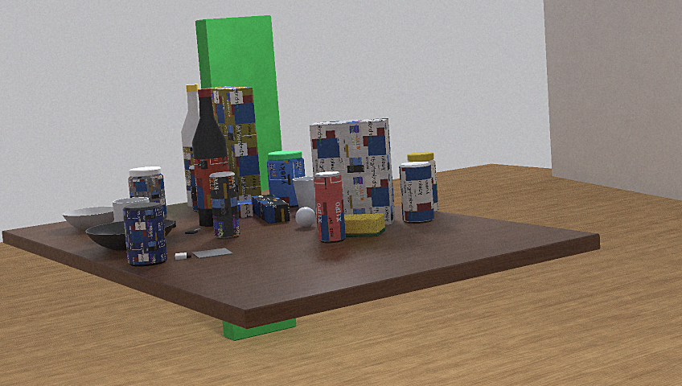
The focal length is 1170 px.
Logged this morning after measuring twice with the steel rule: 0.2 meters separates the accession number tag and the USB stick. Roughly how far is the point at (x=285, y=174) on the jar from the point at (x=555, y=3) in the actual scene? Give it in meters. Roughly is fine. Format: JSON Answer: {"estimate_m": 5.2}
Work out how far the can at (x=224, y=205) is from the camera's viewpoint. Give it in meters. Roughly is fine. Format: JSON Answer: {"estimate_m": 2.4}
